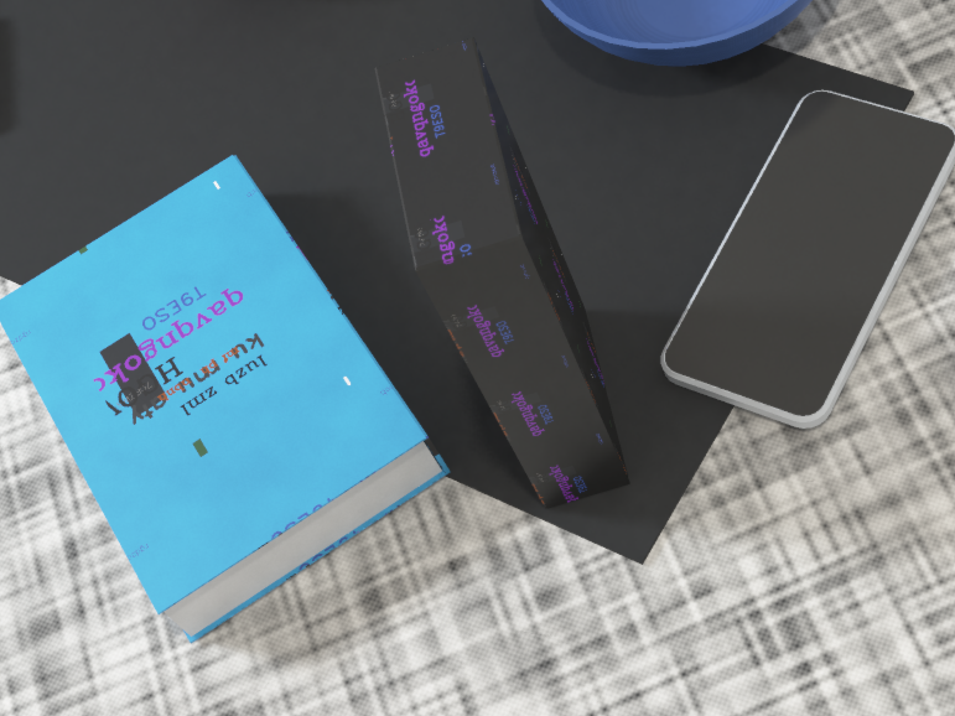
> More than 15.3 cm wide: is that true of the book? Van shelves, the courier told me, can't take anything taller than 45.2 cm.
Nope.
